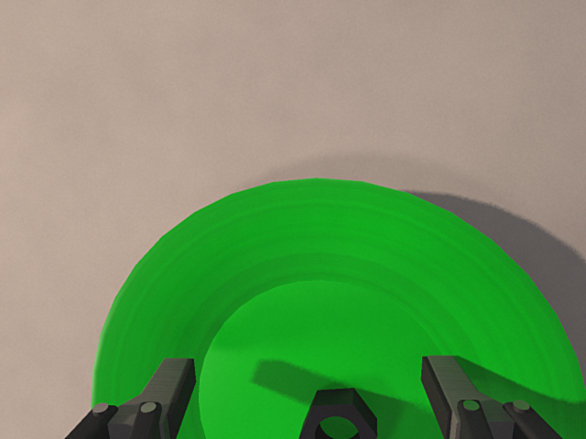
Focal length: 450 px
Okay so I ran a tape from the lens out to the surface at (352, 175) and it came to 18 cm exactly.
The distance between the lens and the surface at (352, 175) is 18 cm.
